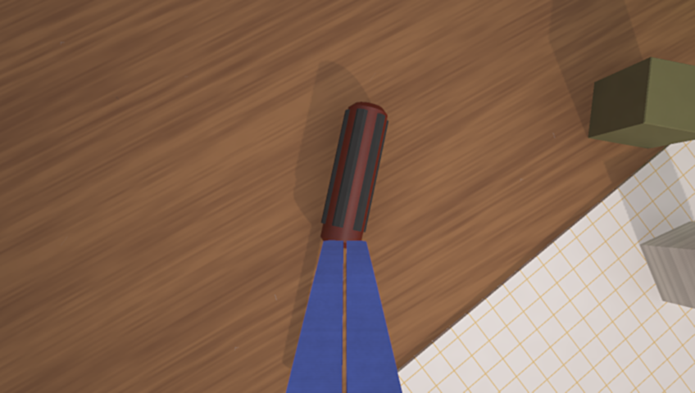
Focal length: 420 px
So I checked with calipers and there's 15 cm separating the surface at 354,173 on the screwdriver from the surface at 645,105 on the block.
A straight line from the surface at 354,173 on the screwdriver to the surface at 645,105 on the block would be 15 cm long.
